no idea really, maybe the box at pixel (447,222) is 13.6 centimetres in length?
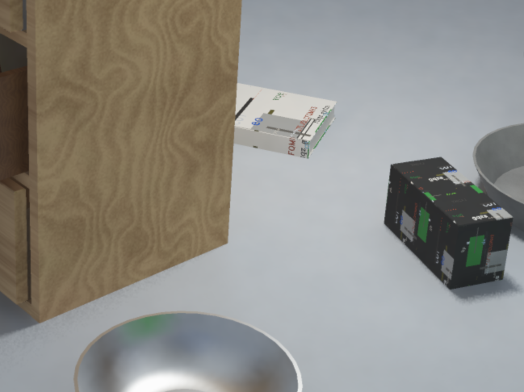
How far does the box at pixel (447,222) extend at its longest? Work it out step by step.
Depth ≈ 119.7 cm
Edges: (389, 175), (503, 271)
Span in the image = √((503 - 389)² + (271 - 175)²) = 149 px
Focal length ≈ 1200 px
Real span = depth · span in the image / focal length = 119.7 · 149 / 1200 = 14.9 cm
